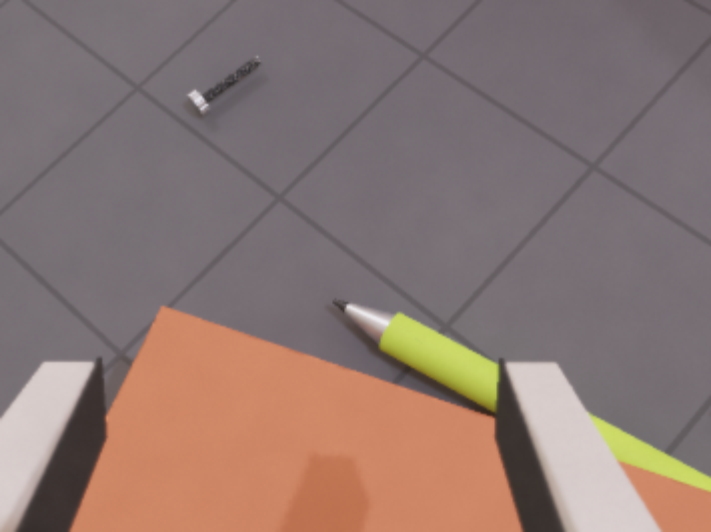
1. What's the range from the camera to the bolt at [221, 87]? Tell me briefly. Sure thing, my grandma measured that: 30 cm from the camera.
Depth: 30 cm.
